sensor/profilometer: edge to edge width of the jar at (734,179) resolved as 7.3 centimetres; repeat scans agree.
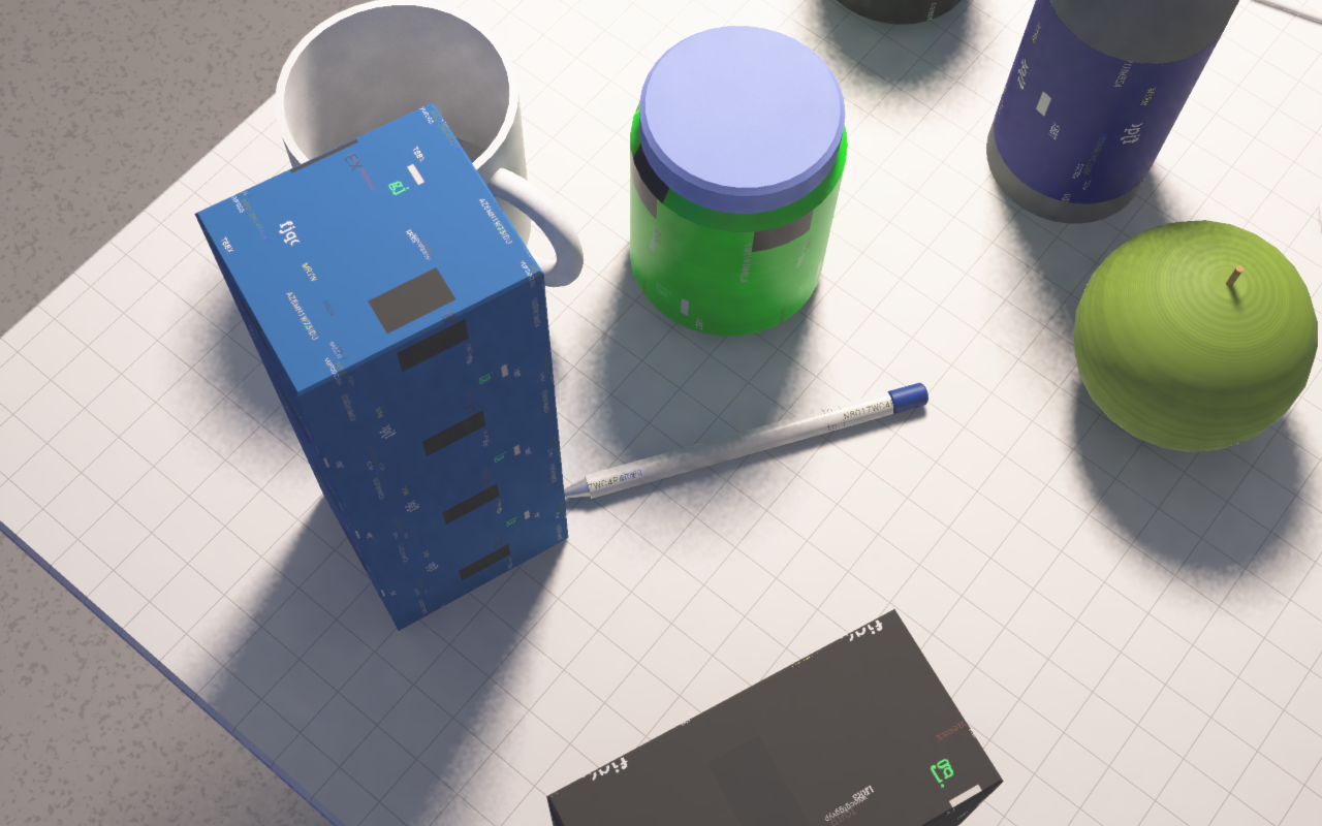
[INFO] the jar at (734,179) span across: 7.3 centimetres
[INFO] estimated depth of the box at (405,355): 40.4 centimetres
